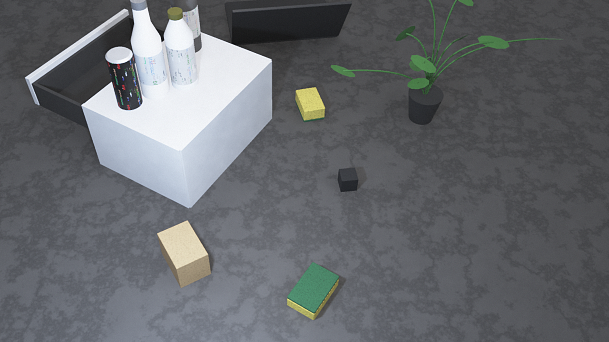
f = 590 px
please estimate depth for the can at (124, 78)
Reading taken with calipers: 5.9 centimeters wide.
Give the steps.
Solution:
Real size = 5.9 cm (from the question)
Edges: (112, 82), (137, 75)
Apparent size = √((137 - 112)² + (82 - 75)²) = 26 px
Depth = focal length · real size / apparent size = 590 · 5.9 / 26 = 133.9 cm
